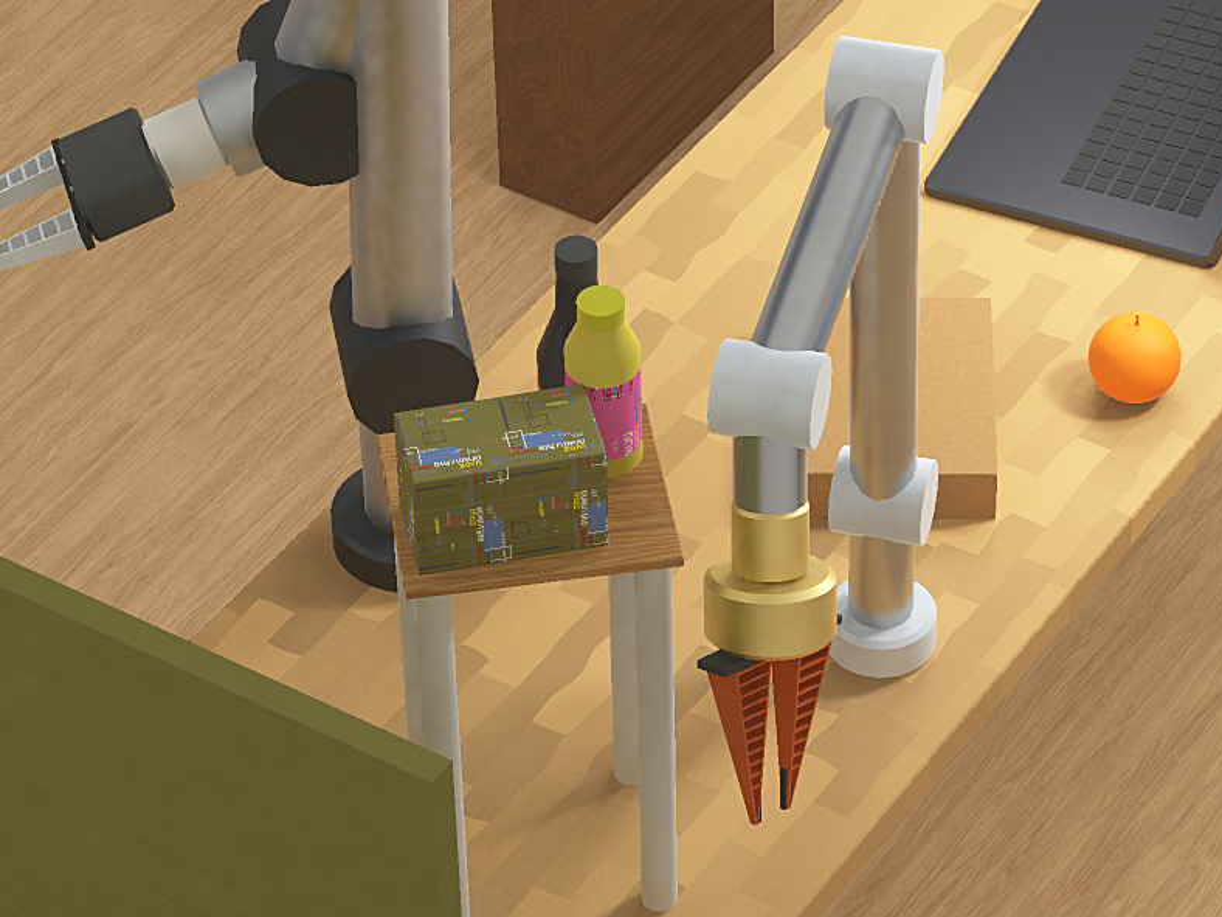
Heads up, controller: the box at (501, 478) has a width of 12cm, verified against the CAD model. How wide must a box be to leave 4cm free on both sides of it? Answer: 20cm
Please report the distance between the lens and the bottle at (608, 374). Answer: 287cm
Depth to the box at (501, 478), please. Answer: 282cm
